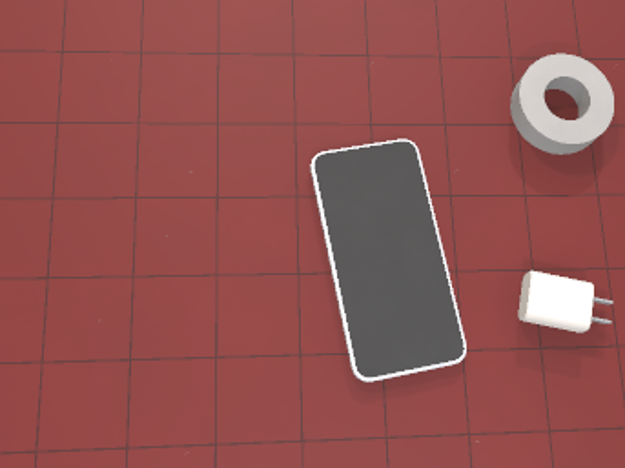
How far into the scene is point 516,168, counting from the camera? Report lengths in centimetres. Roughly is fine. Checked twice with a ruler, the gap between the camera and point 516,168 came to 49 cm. 49 cm
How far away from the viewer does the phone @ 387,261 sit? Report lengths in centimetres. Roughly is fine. 46 cm
